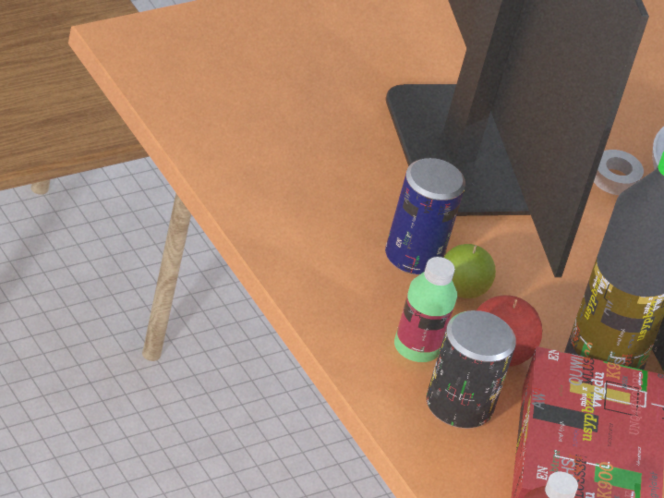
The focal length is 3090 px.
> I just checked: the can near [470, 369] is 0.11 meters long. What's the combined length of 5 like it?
0.55 meters
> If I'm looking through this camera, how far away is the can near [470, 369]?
2.82 meters
